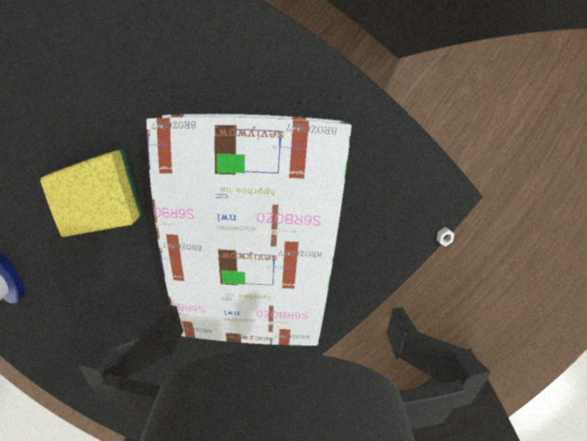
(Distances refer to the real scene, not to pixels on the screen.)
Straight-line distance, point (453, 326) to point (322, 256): 169.2 centimeters.
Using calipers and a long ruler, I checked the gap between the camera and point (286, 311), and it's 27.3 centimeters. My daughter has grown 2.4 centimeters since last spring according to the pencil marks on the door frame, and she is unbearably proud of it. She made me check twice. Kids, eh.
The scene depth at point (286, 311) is 27.3 centimeters.
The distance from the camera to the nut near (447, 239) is 27.7 centimeters.
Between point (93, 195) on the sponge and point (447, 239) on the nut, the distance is 36 centimeters.
